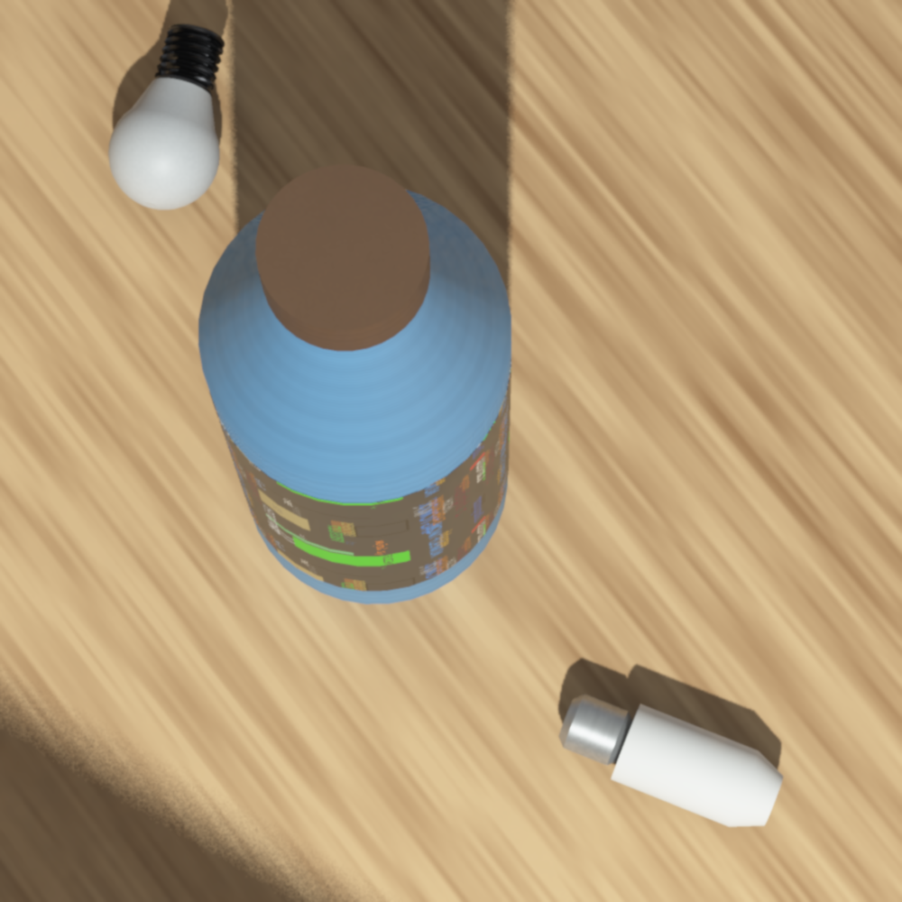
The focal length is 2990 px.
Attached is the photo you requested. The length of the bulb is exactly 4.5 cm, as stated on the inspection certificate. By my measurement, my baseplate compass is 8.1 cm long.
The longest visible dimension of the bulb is 4.5 cm.
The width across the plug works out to 1.8 cm.
